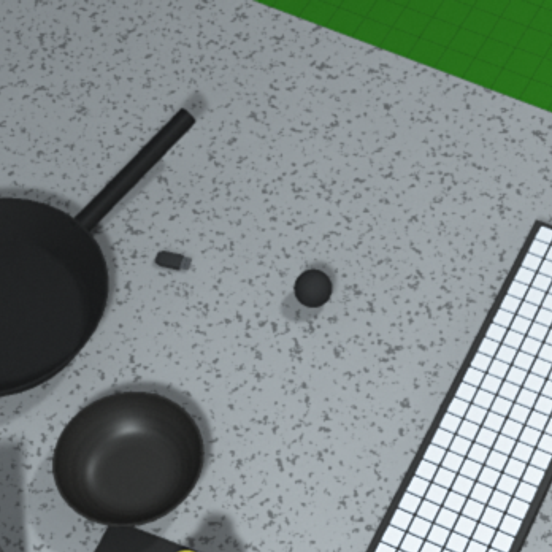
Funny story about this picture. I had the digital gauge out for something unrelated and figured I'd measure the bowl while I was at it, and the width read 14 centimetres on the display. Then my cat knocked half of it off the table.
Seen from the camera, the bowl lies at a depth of 140 centimetres.
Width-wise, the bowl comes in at 14 centimetres.
